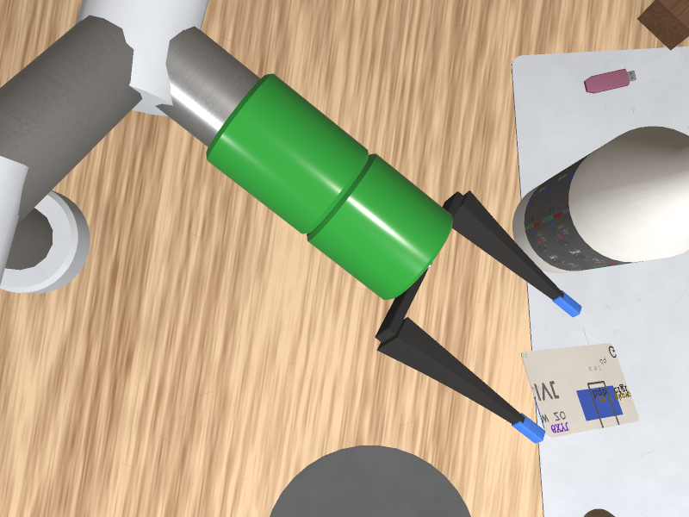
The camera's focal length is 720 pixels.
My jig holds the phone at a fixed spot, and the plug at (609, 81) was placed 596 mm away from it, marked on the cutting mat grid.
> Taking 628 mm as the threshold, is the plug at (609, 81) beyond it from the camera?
No
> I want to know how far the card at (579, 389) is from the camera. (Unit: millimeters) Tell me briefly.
458 mm from the camera.
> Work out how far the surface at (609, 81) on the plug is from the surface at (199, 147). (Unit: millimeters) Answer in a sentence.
It comes to 347 mm.
